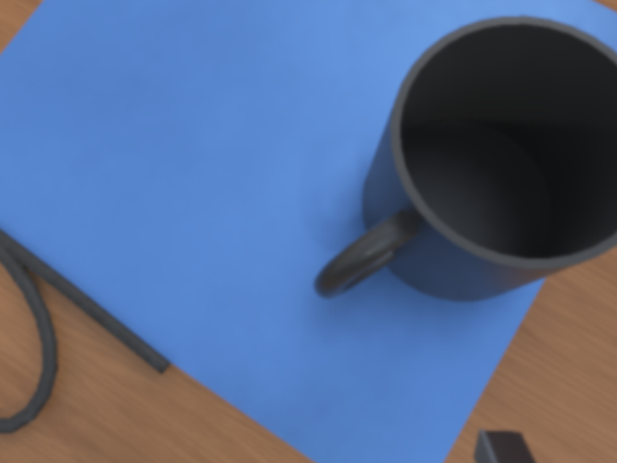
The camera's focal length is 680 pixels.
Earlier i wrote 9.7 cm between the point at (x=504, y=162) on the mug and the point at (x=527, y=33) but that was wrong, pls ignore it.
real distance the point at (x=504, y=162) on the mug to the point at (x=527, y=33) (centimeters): 8.6
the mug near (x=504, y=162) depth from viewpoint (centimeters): 31.2
